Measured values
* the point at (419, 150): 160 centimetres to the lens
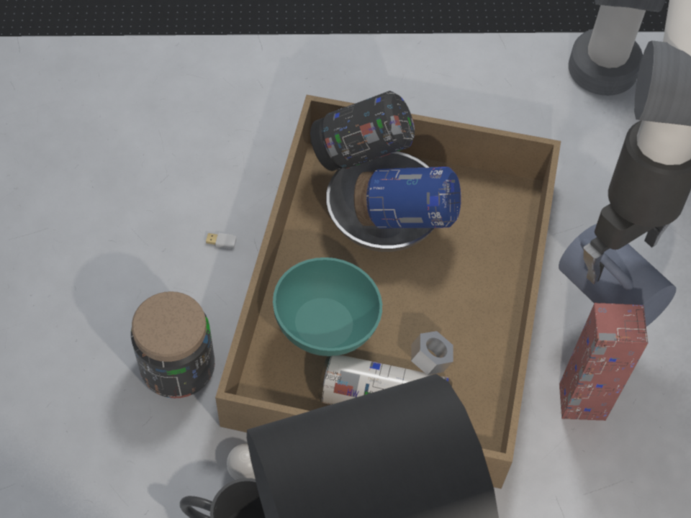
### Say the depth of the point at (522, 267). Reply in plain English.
152.8 centimetres from the camera.

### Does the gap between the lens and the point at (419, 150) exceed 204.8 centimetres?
No.

